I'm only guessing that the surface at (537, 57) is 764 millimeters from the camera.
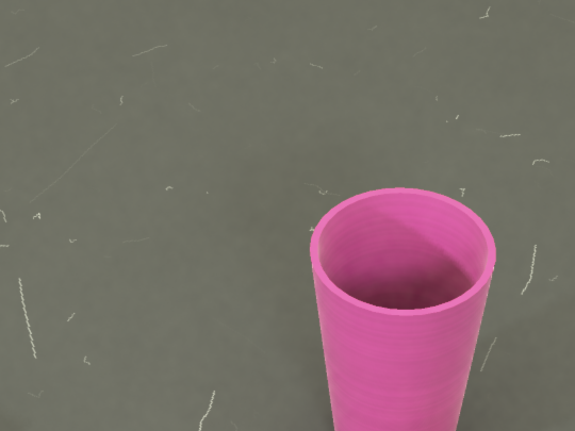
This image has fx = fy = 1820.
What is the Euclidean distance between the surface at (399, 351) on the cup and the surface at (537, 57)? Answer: 322 millimeters.
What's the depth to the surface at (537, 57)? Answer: 971 millimeters.
